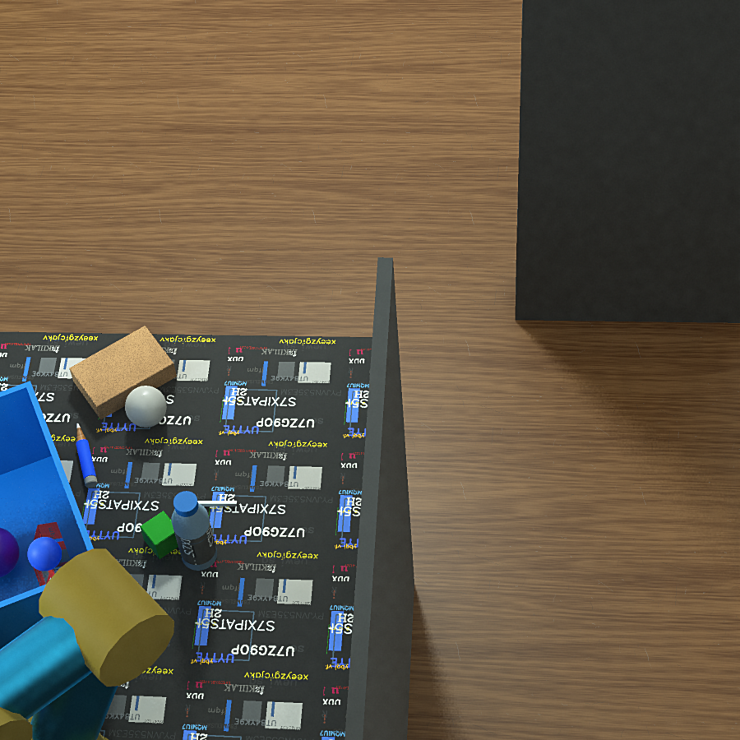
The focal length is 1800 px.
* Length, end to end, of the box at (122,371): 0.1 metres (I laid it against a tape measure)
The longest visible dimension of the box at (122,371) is 0.1 metres.
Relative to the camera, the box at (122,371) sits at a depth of 1.96 metres.
